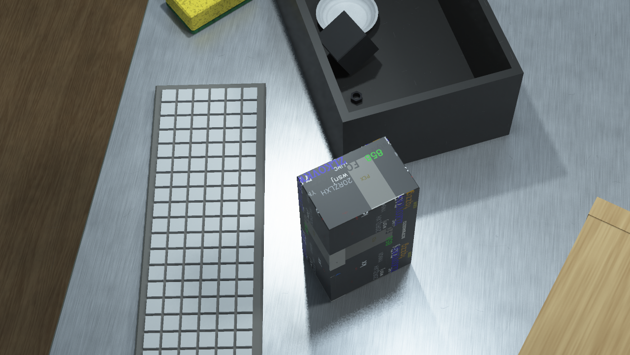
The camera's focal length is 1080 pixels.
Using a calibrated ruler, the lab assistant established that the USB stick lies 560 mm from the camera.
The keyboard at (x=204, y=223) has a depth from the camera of 1173 mm.
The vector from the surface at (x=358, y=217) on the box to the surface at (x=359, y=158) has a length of 64 mm.
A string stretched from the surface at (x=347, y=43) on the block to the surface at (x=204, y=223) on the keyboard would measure 265 mm.
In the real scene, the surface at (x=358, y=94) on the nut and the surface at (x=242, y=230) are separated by 223 mm, point to point.
